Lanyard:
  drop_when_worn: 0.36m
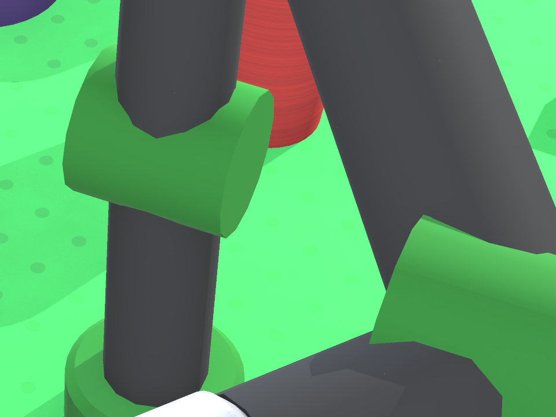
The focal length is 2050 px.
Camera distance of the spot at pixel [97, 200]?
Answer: Depth: 0.98m.
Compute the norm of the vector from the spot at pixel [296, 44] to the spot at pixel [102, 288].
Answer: Roughly 0.15m in a straight line.
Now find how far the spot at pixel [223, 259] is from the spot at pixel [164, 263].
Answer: It's about 0.17m.
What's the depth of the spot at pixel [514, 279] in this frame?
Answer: 0.45m, roughly.
